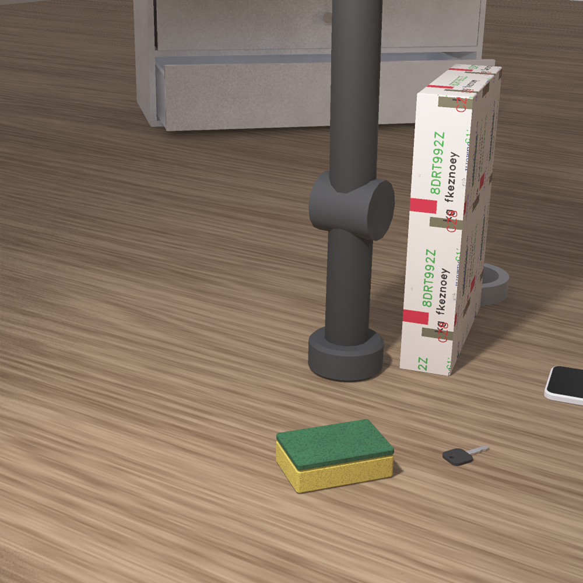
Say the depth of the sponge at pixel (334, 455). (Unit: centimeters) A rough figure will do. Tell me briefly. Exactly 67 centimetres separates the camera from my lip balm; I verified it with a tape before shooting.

About 85 centimetres.

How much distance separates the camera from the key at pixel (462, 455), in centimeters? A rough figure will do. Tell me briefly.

Around 91 centimetres.

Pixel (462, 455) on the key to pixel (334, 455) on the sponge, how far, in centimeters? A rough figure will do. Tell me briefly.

I get 13 centimetres.

